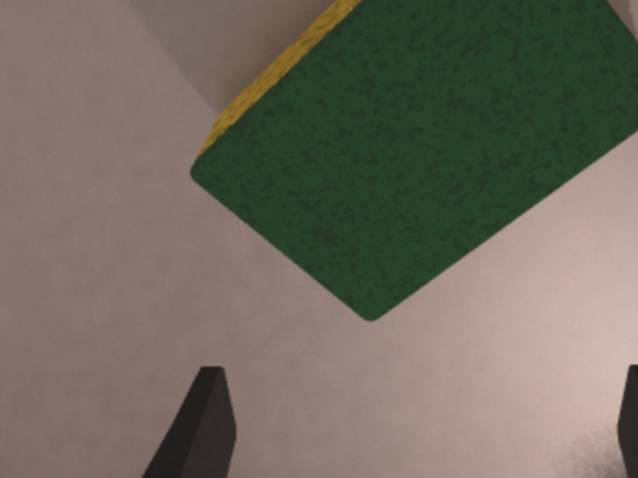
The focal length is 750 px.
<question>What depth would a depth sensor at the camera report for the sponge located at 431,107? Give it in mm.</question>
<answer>Around 171 mm</answer>
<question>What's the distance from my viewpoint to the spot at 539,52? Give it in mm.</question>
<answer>Around 161 mm</answer>
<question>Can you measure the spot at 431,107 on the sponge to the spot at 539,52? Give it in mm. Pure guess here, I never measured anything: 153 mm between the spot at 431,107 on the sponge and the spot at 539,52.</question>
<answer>Around 27 mm</answer>
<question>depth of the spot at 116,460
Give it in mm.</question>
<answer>Around 304 mm</answer>
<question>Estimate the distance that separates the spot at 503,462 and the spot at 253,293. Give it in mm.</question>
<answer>Around 121 mm</answer>
